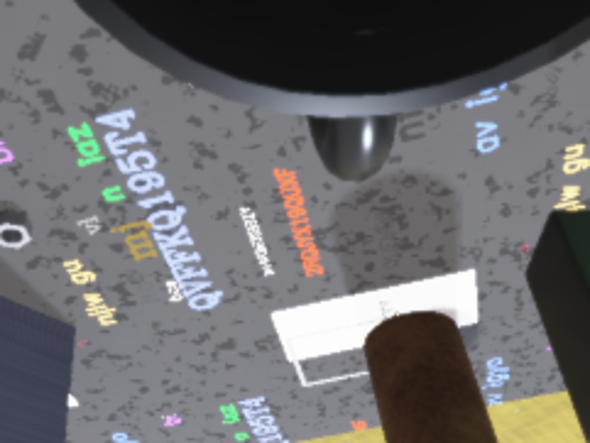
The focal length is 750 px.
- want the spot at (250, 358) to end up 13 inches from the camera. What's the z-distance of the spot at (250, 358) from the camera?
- 11.2 inches
